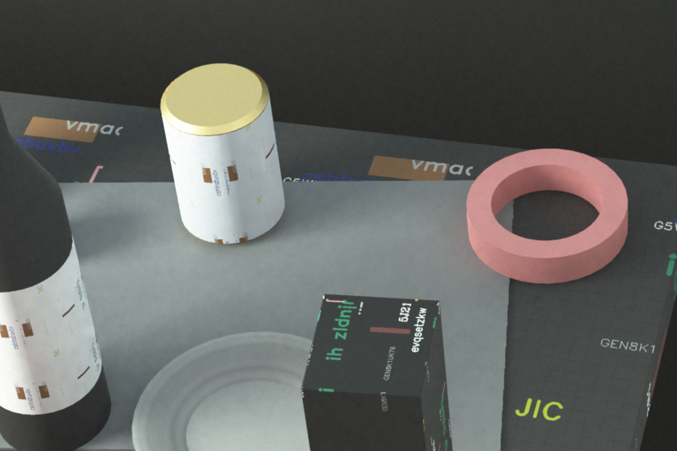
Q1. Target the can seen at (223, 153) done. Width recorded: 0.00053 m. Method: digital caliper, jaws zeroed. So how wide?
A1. Roughly 0.07 m. The 0.00053 m figure must have the wrong number or unit.

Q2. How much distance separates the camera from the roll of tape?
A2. Approx. 1.54 m

